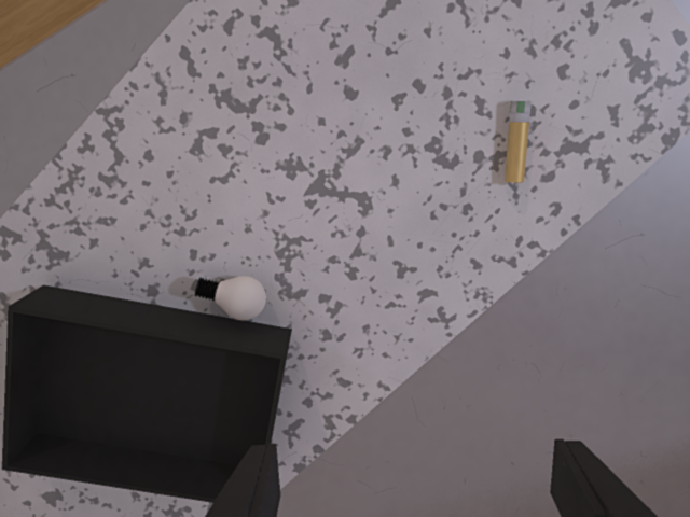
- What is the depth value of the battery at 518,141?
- 30.5 cm.
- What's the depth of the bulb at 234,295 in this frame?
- 31.2 cm.
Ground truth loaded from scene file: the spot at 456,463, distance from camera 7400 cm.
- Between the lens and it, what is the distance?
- It looks closer to 37.1 cm, so I'd double-check that 7400 cm.
